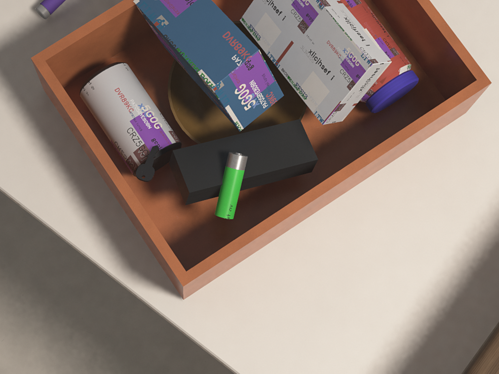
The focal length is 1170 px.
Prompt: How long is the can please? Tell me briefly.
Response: The true length of the can, not its pixel size, is 0.13 meters.

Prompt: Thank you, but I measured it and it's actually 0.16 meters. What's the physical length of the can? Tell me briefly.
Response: The overall length of the can works out to 0.16 meters.

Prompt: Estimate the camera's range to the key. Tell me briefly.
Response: The key is at a depth of 1.57 meters.

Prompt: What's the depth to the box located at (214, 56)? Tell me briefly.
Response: In camera coordinates, the box located at (214, 56) has a depth of 1.48 meters.

